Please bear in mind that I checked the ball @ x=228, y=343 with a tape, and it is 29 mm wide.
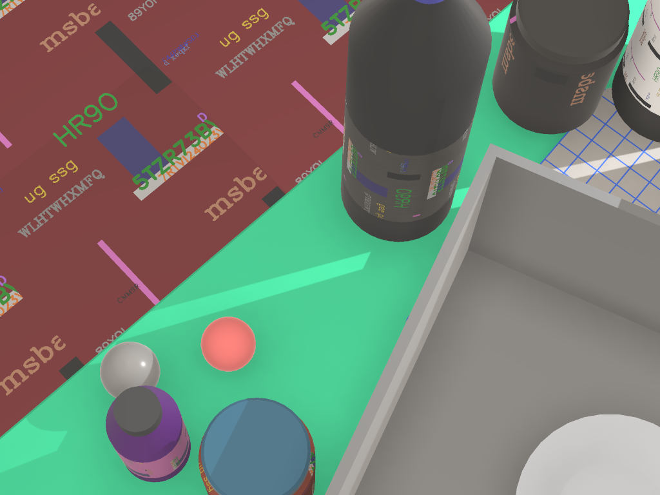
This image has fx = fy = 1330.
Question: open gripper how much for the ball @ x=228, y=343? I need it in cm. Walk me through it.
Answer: Real span ≈ 2.9 cm (from the question)
So the width is 2.9 cm.
